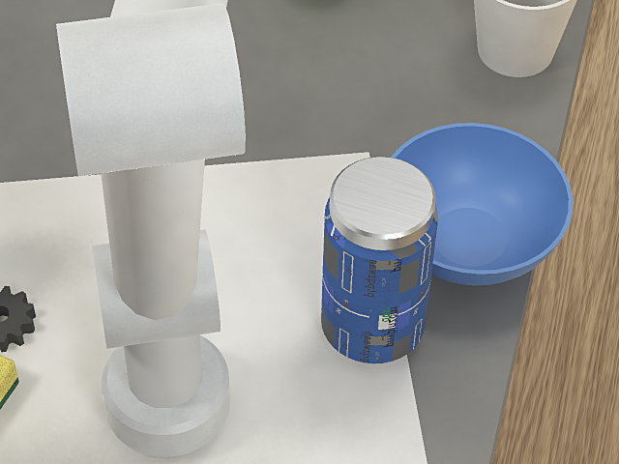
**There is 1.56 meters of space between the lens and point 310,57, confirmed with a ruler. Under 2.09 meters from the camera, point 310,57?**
yes

